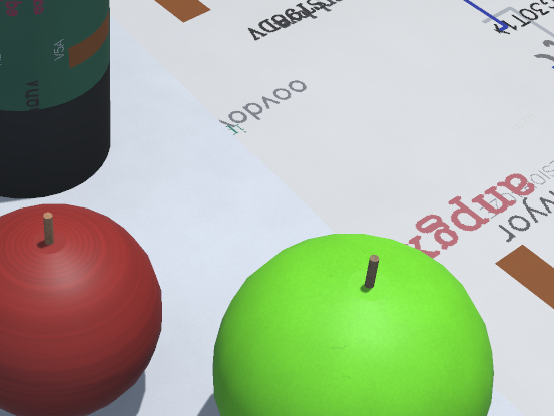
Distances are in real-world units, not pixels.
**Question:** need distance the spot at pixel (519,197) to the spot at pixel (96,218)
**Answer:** 17.2 cm

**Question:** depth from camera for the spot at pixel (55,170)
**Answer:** 44.9 cm

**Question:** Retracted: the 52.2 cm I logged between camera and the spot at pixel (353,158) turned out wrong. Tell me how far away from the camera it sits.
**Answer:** 48.3 cm

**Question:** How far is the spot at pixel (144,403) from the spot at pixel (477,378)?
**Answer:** 10.7 cm

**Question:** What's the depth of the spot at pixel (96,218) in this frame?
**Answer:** 37.5 cm

